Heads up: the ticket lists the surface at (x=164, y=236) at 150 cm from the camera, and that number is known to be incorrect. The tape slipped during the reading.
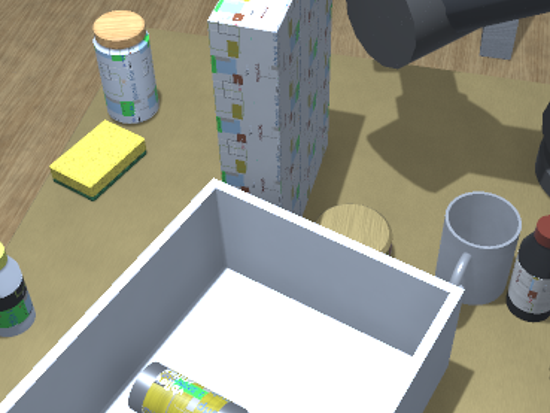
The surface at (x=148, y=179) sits 101.4 cm from the camera.
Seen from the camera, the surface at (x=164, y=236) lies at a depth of 79.7 cm.
